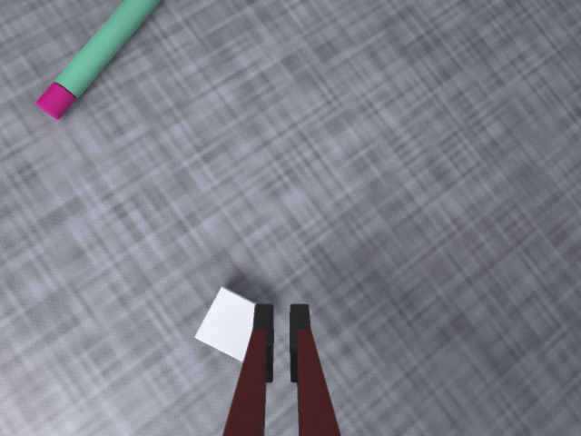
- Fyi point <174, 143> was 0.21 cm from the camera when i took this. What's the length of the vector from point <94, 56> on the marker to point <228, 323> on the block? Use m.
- around 0.145 meters
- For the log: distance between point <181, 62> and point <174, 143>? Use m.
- around 0.045 meters
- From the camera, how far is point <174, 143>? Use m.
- It looks closer to 0.21 meters, so I'd double-check that 0.21 cm.
